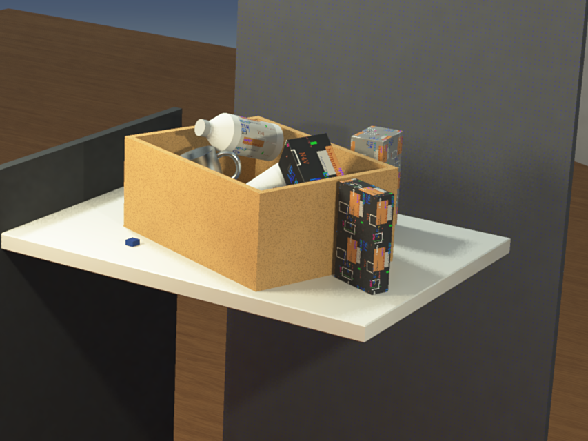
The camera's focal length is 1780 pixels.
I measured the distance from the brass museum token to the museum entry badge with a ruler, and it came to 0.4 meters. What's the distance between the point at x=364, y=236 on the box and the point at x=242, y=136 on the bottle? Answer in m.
0.36
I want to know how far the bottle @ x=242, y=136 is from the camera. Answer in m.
3.18
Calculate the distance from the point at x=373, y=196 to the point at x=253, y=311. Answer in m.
0.27
